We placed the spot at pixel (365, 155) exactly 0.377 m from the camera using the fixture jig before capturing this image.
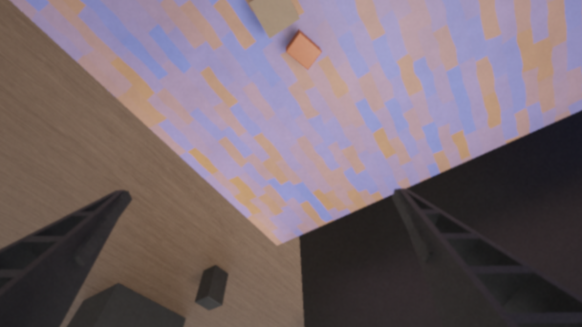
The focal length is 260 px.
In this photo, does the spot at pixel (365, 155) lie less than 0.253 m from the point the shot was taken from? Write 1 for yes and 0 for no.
0
